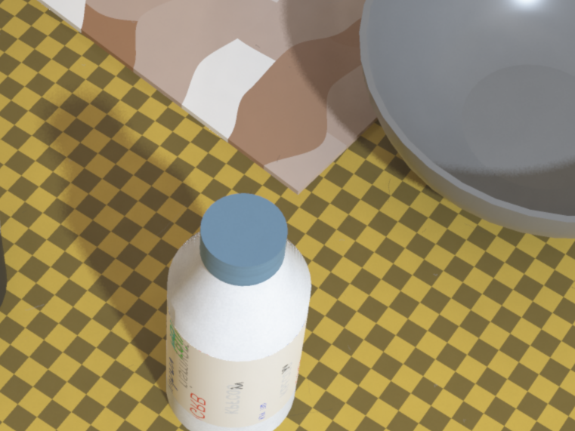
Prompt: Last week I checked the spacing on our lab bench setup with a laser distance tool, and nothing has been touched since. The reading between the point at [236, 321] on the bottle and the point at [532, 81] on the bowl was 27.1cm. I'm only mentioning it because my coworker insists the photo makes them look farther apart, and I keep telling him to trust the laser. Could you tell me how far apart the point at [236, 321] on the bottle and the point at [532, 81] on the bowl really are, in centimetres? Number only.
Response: 27.1

